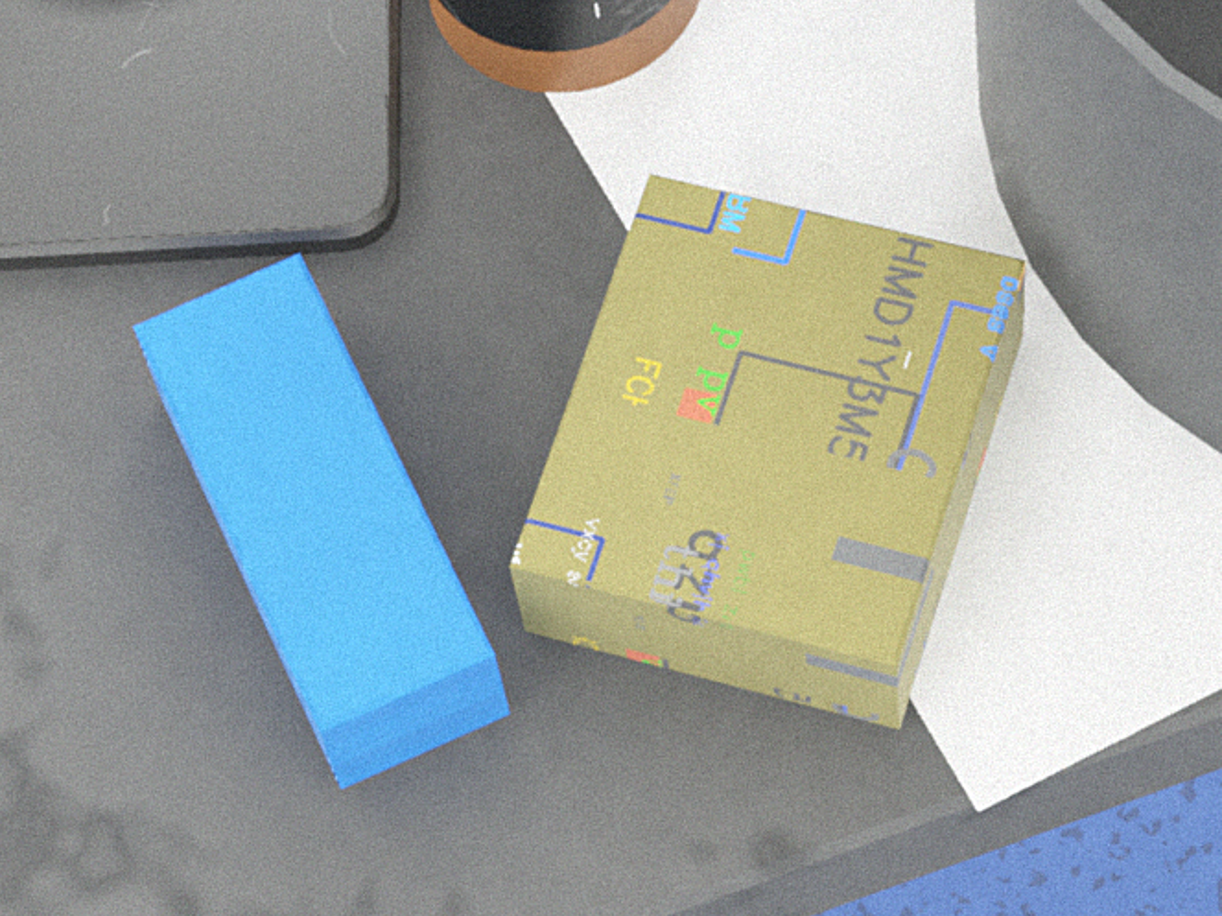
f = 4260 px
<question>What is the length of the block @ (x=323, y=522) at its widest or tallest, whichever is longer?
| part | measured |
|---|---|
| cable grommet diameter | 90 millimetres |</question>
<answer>Probably 91 millimetres.</answer>
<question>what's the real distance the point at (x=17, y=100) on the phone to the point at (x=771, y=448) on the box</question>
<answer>The distance is about 169 millimetres.</answer>
